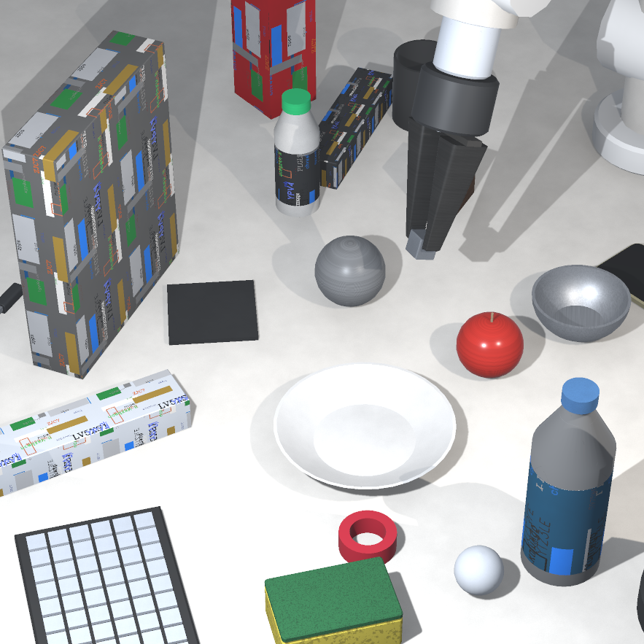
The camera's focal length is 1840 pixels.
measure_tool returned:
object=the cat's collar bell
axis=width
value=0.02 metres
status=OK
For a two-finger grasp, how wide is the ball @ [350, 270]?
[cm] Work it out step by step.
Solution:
Depth ~ 182.8 cm
Edges: (315, 271), (385, 271)
Span in pixels = 385 - 315 = 70 px
Real span = depth * span in pixels / focal length = 182.8 * 70 / 1840 = 7.0 cm
